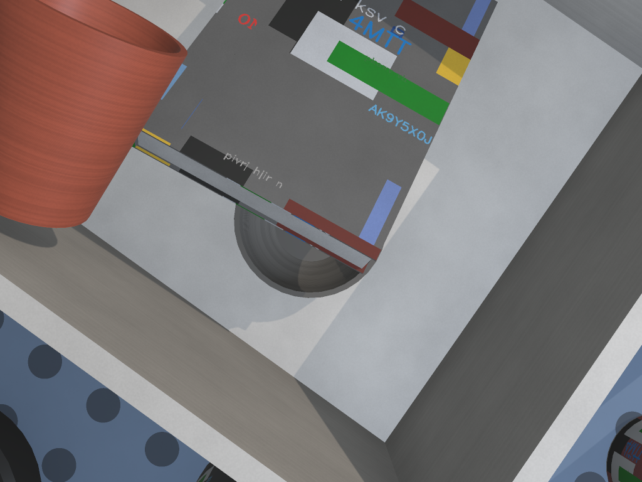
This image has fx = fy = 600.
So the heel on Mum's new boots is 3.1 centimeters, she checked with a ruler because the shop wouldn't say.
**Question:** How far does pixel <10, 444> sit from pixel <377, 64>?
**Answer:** 30 centimeters

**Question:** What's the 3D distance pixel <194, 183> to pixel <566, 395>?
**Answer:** 25 centimeters

